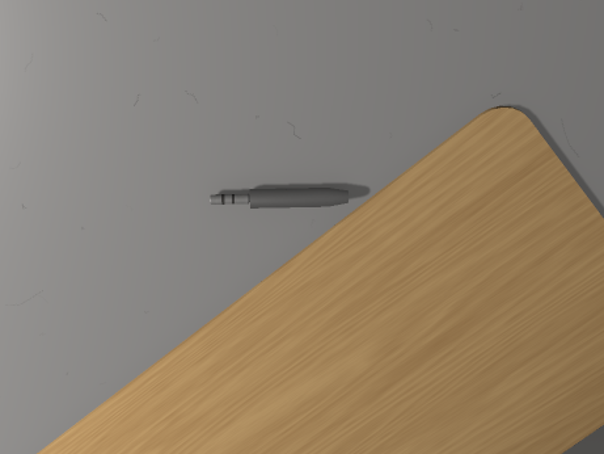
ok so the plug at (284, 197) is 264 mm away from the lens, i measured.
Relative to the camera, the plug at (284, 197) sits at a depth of 264 mm.
